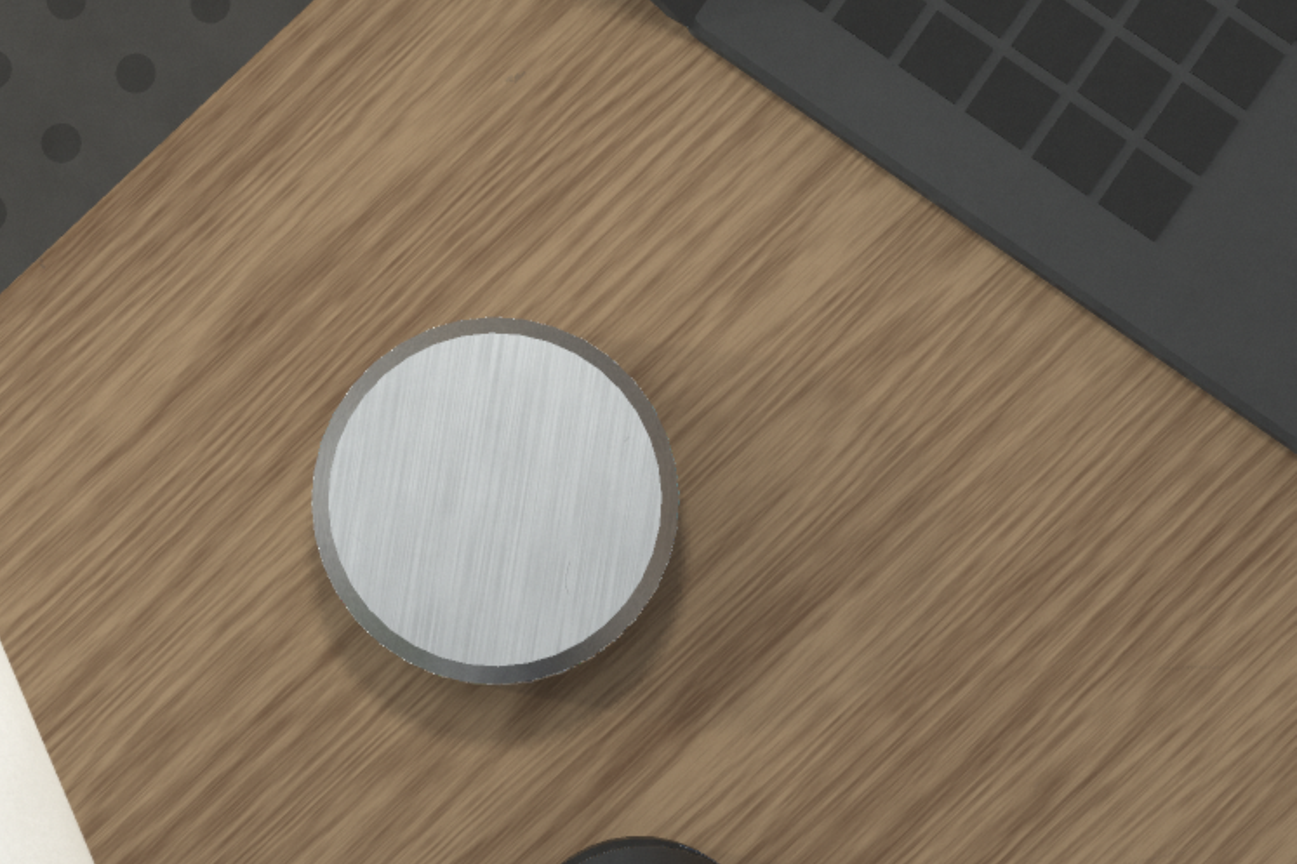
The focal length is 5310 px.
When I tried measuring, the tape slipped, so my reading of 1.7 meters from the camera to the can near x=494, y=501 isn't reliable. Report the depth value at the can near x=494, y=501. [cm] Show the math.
Actual size ≈ 8.4 cm
Endpoints: (365, 630), (624, 372)
Size in pixels = sqrt((624 - 365)^2 + (630 - 372)^2) = 366 px
Distance from the camera = focal length * actual size / size in pixels = 5310 * 8.4 / 366 = 121.9 cm
